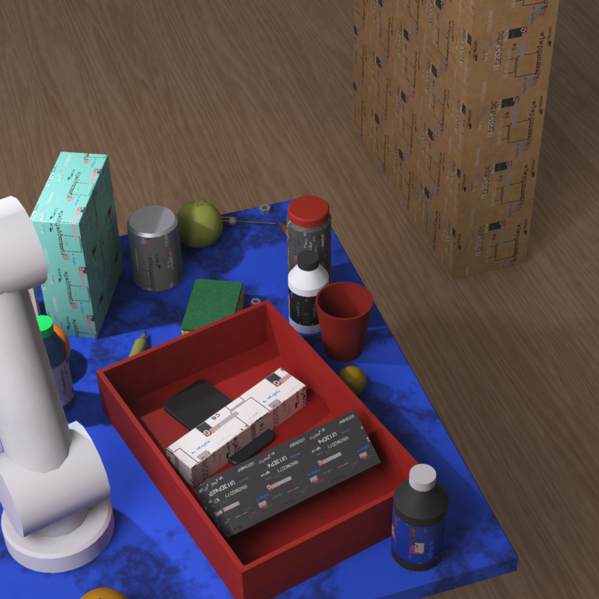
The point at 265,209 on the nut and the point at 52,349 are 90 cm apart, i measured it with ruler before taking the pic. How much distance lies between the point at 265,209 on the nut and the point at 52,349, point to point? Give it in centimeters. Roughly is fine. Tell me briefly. 90 cm
